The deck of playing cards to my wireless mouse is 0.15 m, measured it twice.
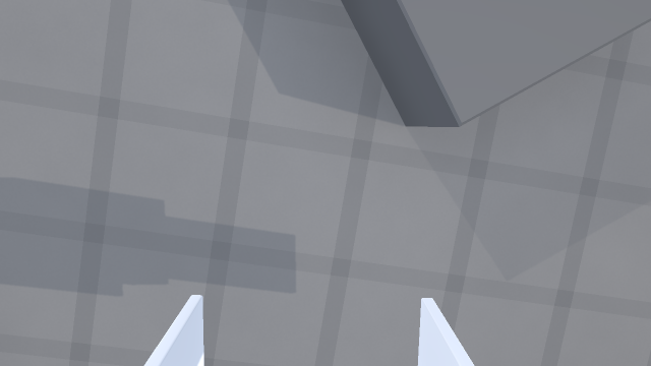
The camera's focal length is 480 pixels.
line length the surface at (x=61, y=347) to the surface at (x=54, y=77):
0.1 m
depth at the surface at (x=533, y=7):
0.12 m
